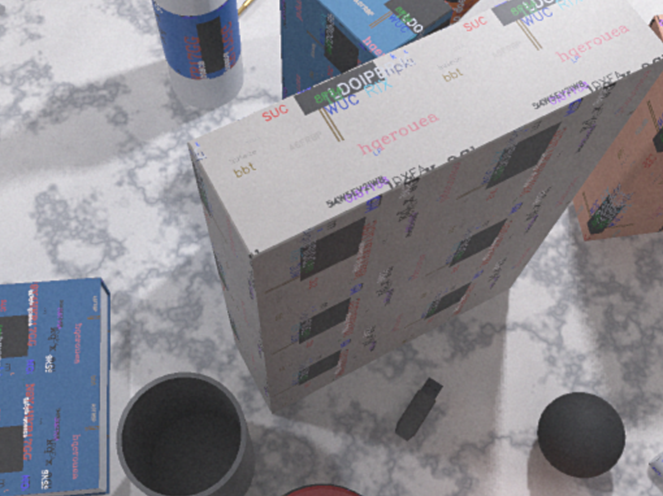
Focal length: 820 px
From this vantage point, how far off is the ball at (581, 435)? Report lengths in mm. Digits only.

519

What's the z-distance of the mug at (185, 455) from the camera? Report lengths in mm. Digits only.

553

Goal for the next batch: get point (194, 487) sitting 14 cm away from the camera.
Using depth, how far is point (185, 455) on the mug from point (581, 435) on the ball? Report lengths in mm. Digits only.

261

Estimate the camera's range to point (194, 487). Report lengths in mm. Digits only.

545

